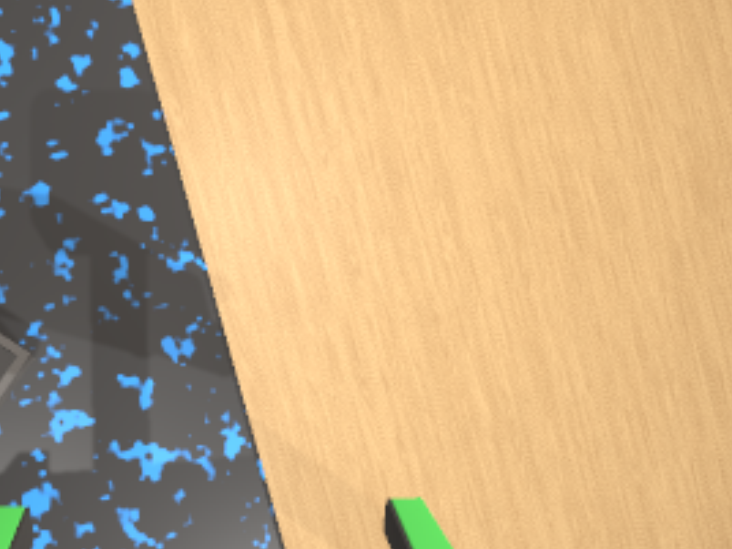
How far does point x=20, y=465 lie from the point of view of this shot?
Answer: 18.3 centimeters.
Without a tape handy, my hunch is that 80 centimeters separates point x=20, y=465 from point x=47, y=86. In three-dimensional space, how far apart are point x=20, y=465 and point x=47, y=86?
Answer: 11.2 centimeters.
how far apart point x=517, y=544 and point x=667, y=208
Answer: 68.5 centimeters.
